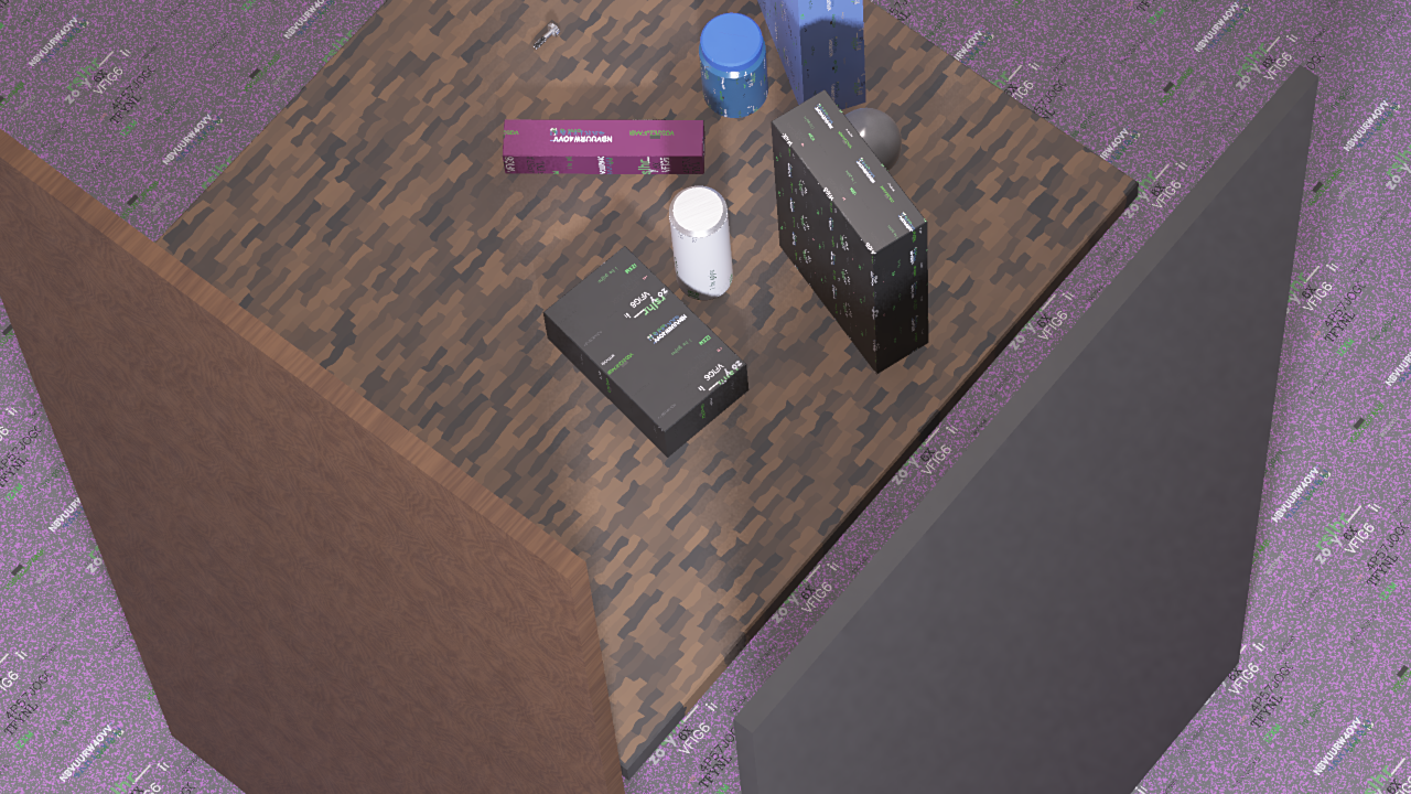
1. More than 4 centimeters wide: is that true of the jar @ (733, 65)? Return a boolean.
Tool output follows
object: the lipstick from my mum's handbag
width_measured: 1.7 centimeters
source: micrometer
True
